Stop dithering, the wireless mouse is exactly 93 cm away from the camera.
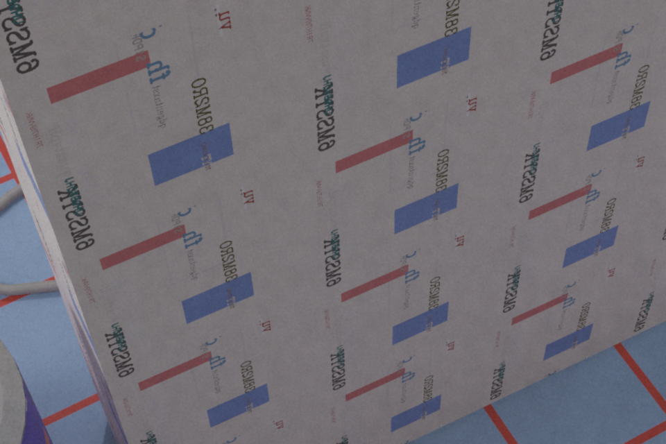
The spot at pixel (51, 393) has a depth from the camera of 43.5 cm.
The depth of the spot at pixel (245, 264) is 30.1 cm.
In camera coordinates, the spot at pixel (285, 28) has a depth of 24.7 cm.
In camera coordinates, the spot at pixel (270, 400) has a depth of 35.7 cm.
